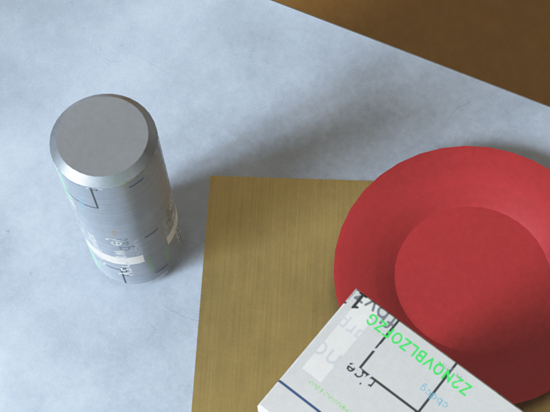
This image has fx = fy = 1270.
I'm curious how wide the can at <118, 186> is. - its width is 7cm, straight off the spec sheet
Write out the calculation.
Physical size = 7.0 cm (as stated)
There's nothing to calculate: the width is 7.0 cm.
